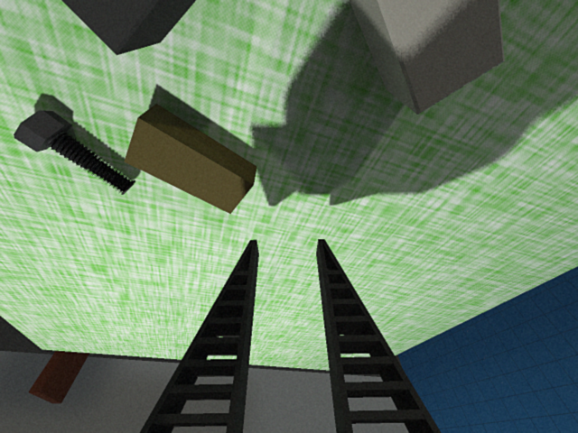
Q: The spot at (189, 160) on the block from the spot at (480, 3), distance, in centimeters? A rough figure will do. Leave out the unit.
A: 12
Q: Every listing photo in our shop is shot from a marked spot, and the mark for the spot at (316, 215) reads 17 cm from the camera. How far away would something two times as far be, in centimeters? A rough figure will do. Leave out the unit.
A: 34
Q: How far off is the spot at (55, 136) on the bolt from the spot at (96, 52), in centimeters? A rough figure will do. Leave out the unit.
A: 5
